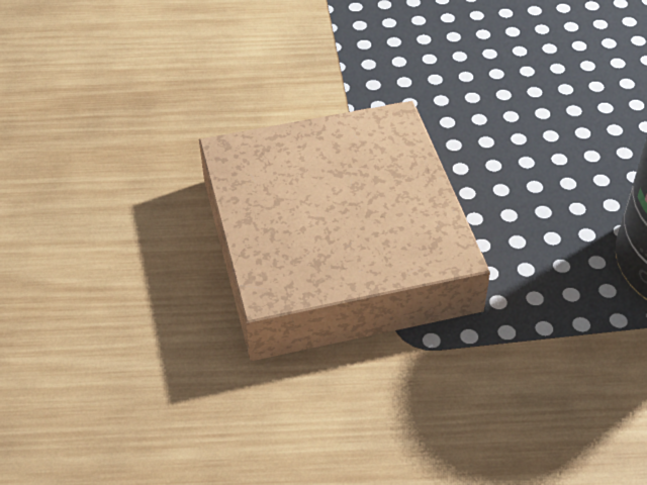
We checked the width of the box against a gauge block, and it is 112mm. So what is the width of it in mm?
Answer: No need to estimate: it's 112mm.
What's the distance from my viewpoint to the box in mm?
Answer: Depth: 505mm.
